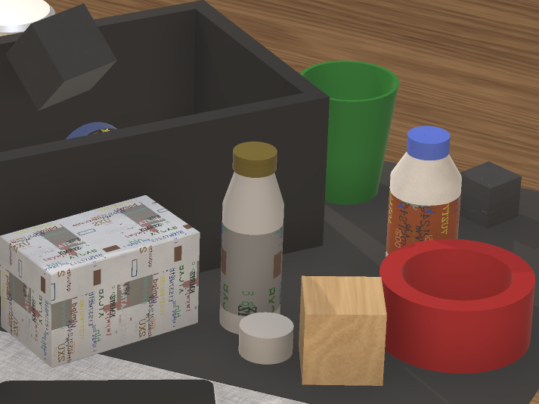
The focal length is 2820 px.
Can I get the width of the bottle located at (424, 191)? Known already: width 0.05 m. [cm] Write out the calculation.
True size = 5.0 cm, as given
Answer: 5.0 cm
